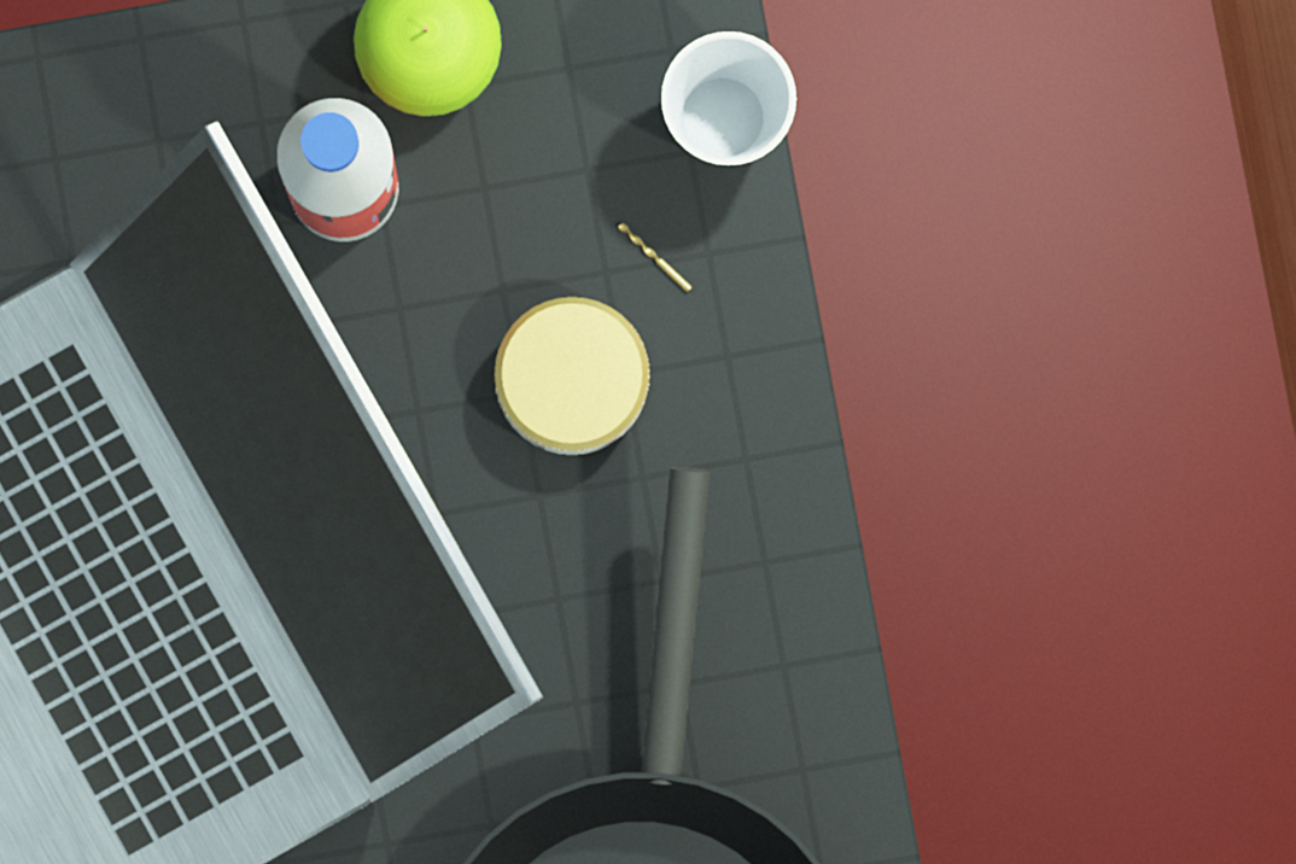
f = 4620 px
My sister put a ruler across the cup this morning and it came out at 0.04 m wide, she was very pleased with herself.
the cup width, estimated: 0.04 m.
